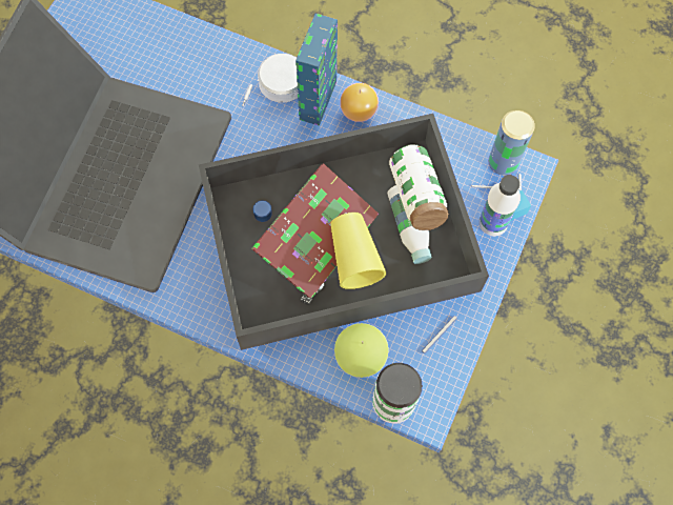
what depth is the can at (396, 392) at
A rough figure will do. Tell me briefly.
The camera is separated from the can at (396, 392) by 1.2 m.

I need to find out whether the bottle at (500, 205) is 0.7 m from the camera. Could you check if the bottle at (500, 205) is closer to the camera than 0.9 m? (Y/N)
N.

